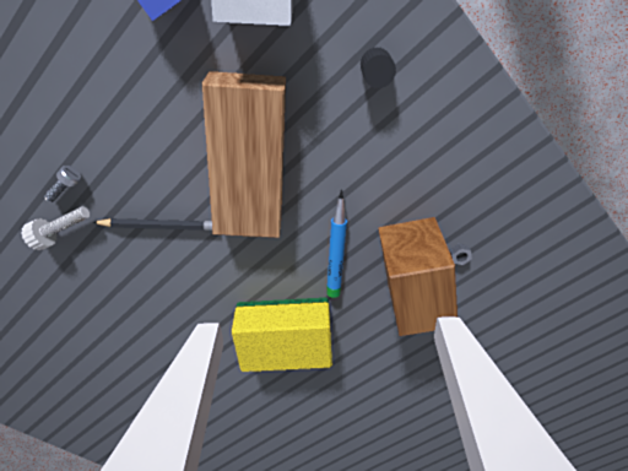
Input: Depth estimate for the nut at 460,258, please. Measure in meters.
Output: 0.4
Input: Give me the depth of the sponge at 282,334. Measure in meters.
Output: 0.403
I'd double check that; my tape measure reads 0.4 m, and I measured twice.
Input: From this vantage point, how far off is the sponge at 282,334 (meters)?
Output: 0.4
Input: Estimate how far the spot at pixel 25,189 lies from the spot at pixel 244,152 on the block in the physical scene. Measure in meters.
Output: 0.186
